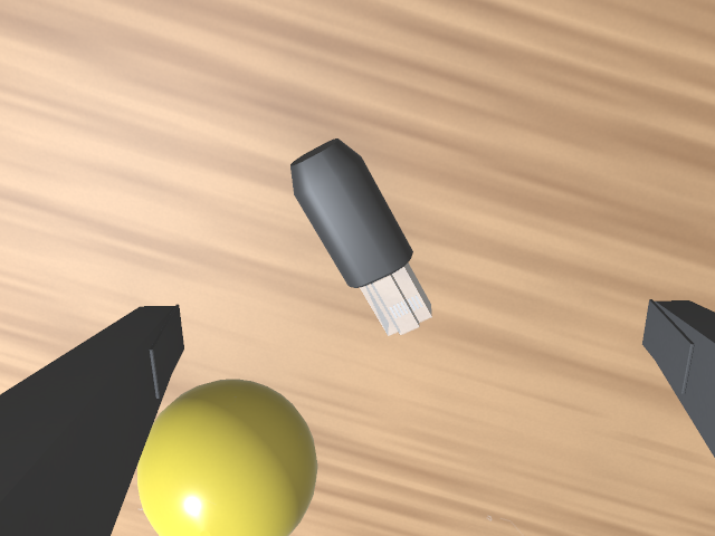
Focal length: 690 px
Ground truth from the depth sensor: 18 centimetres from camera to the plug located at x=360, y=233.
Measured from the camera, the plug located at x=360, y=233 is 18 centimetres away.
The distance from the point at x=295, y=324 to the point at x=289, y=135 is 6 centimetres.
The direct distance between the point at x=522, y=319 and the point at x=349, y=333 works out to 5 centimetres.
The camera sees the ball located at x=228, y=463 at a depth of 18 centimetres.
